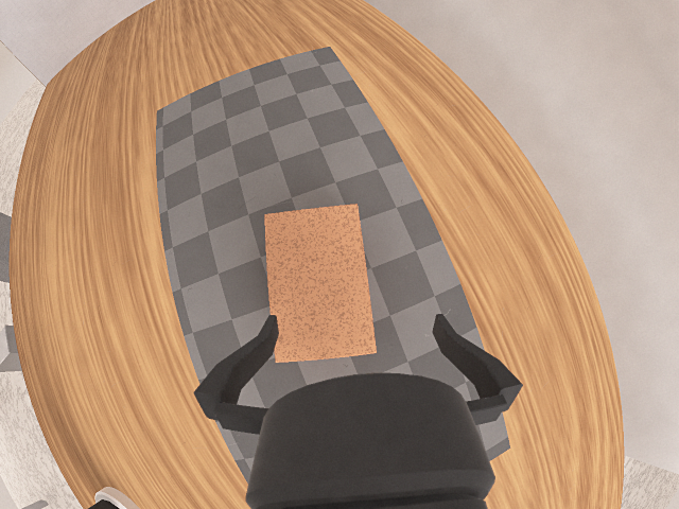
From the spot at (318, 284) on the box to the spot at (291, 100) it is 21.3 cm.
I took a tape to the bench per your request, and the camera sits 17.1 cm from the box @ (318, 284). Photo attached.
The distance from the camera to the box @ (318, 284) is 17.1 cm.
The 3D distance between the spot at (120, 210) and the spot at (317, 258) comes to 25 cm.
